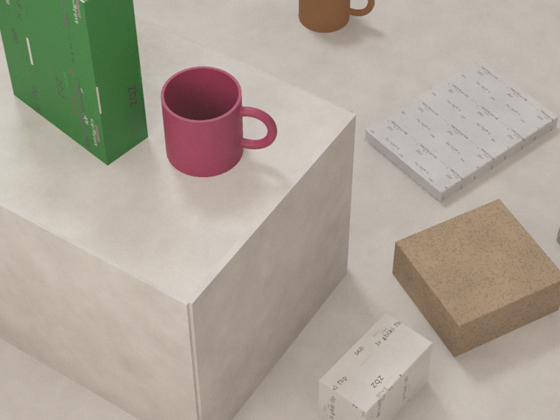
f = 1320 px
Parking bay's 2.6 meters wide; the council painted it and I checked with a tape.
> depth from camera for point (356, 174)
~1.68 meters.
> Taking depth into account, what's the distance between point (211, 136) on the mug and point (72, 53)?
~0.15 meters.
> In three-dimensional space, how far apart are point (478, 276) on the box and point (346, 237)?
~0.16 meters.
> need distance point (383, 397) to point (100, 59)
~0.46 meters.
